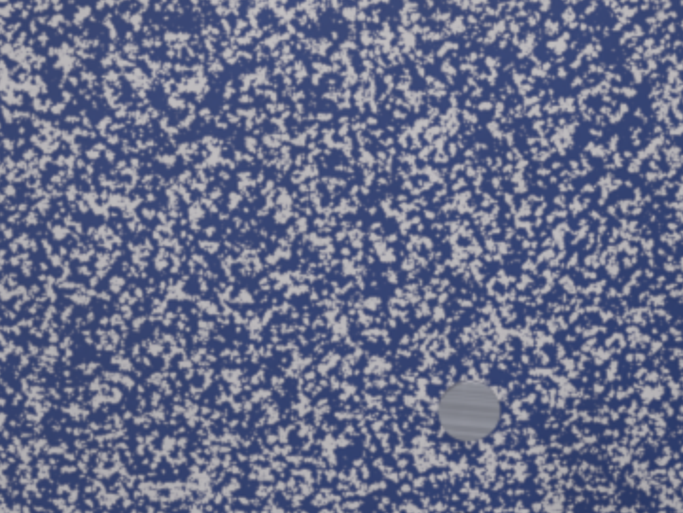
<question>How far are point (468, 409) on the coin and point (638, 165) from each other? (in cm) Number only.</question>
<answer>9.4</answer>
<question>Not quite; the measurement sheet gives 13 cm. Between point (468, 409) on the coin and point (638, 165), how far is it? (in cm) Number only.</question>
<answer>13</answer>
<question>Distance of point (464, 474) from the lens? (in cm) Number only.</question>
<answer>34.4</answer>
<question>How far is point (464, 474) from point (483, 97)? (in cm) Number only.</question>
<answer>16.8</answer>
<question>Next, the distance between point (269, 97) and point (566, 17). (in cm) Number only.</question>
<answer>12.9</answer>
